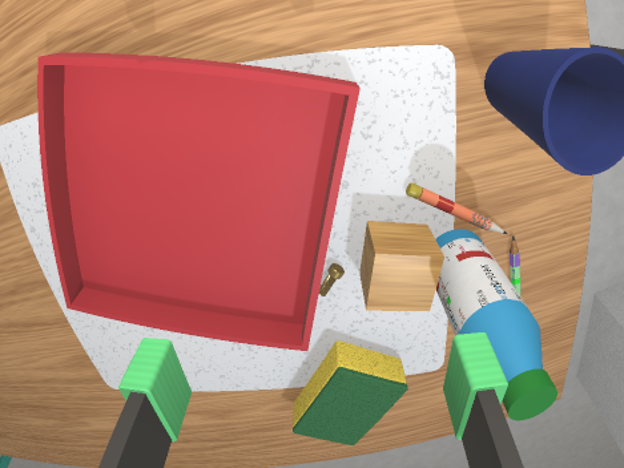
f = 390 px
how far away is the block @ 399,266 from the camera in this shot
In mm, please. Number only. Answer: 257
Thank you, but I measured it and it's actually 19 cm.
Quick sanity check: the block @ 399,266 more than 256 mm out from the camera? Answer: No.
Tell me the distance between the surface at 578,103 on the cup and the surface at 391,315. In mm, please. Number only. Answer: 171
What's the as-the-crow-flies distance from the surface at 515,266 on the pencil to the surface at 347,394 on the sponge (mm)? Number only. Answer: 137
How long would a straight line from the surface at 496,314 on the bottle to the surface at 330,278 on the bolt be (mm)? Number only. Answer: 101
